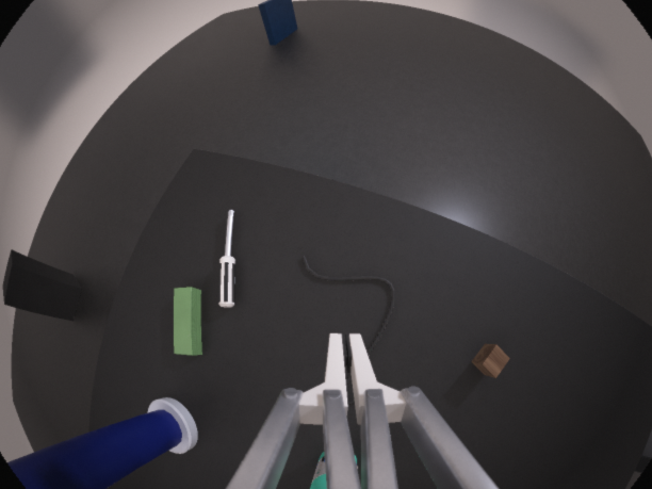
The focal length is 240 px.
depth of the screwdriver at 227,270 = 11.4 inches
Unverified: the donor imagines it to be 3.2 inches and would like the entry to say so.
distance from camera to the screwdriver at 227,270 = 11.4 inches
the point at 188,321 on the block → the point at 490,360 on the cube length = 14.8 inches
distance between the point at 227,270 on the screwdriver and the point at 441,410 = 12.8 inches
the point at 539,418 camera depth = 7.1 inches
